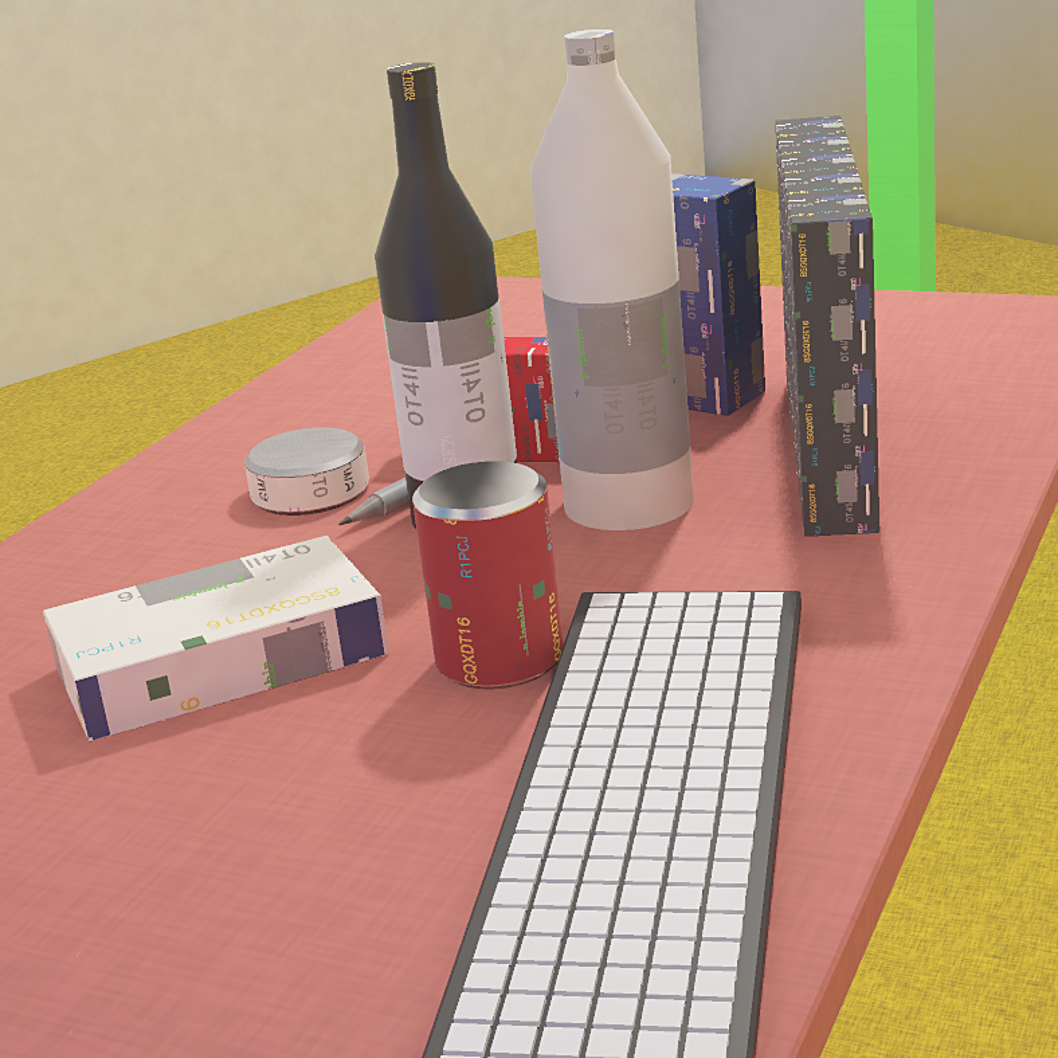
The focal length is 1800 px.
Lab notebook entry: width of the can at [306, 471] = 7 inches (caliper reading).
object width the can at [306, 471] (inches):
7
